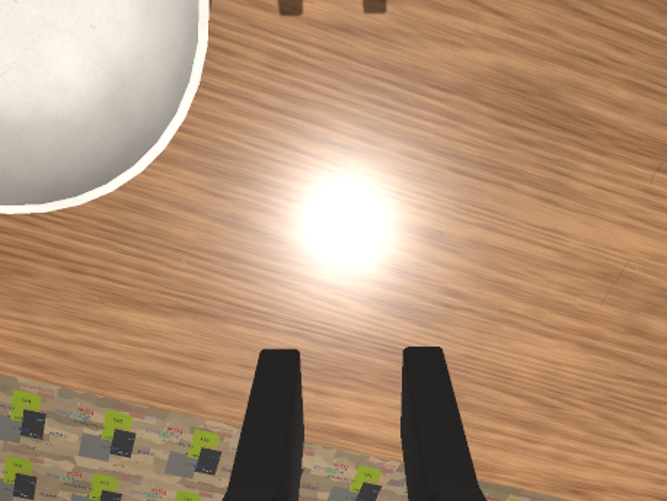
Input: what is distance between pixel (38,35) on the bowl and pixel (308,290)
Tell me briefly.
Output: About 0.138 meters.
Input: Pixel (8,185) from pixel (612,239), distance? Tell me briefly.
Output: Estimated: 0.234 meters.
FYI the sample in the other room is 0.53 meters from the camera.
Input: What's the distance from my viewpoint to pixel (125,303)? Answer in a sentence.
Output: It's roughly 0.249 meters from the lens.
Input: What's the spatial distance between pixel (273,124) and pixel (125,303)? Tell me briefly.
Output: 0.103 meters
